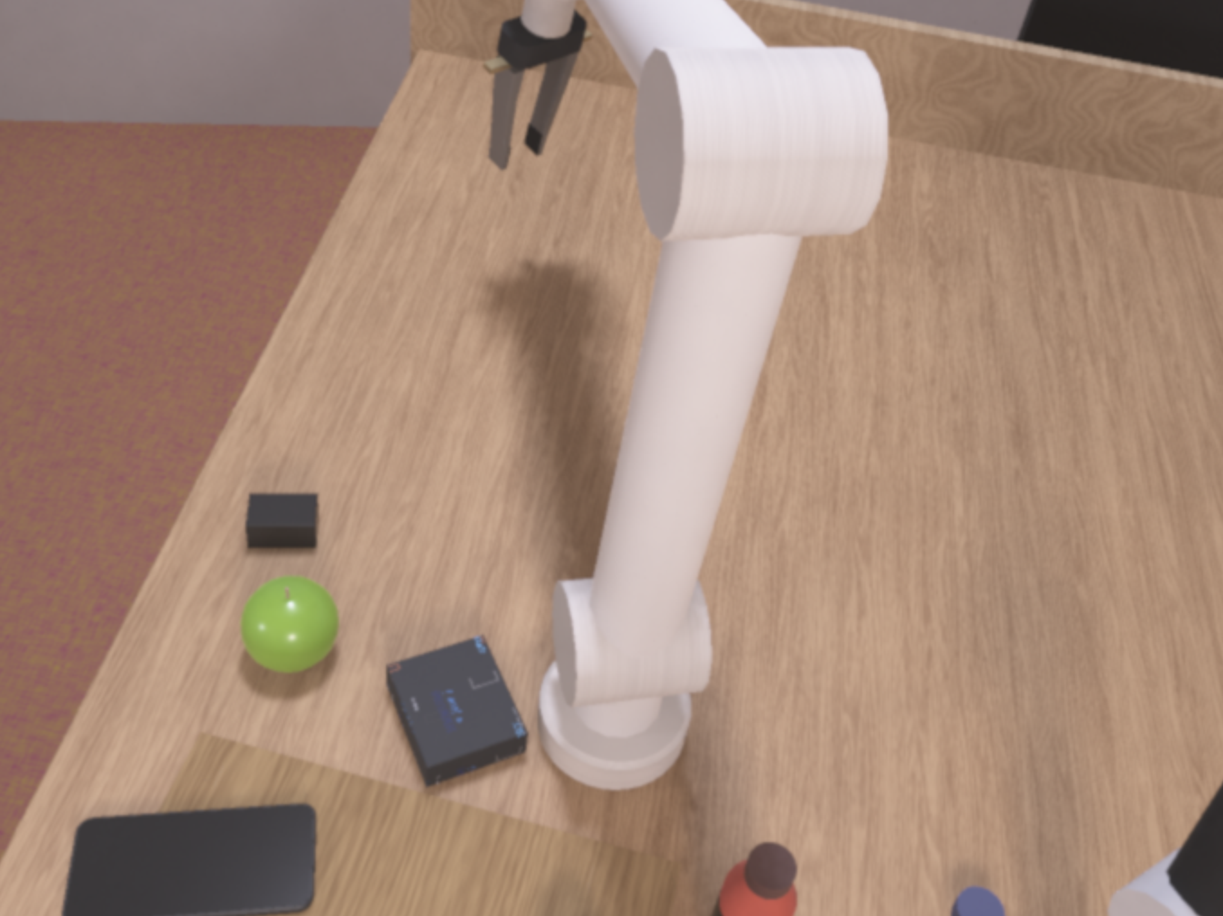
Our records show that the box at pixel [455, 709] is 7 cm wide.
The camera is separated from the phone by 77 cm.
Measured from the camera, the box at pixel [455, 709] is 85 cm away.
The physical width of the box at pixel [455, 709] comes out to 7 cm.
